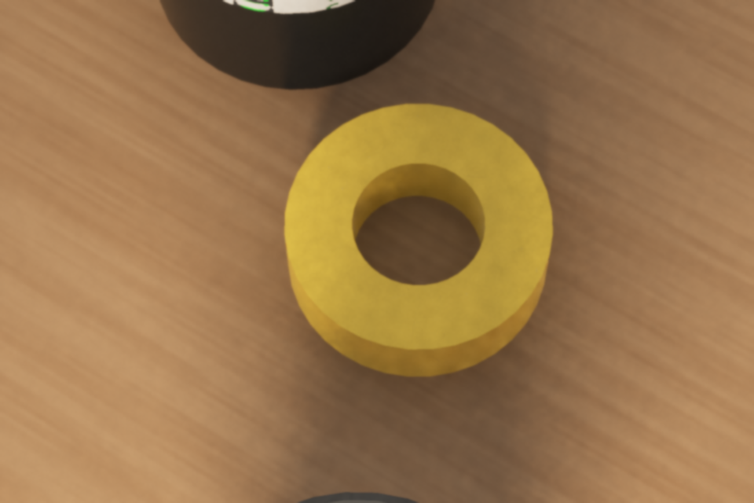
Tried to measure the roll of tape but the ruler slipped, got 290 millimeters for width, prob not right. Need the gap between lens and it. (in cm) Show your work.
Real size ≈ 6.3 cm
Edge pixels: (285, 240), (550, 240)
Size in the image = 550 - 285 = 265 px
Focal length ≈ 2100 px
Depth = focal length · real size / size in the image = 2100 · 6.3 / 265 = 49.9 cm
